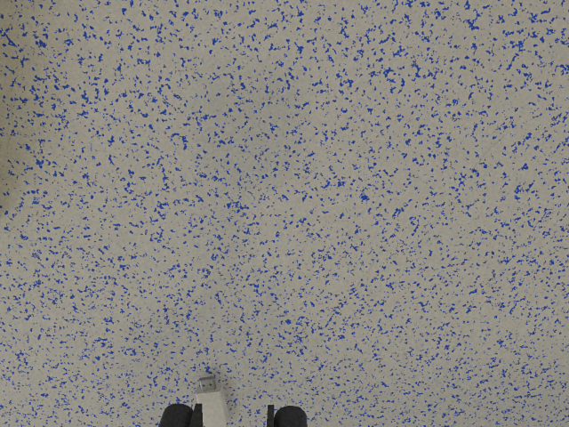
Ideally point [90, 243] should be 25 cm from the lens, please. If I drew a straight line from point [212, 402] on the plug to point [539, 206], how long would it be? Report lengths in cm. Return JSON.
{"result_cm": 18.8}

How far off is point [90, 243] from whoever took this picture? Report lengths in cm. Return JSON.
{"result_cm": 20.2}

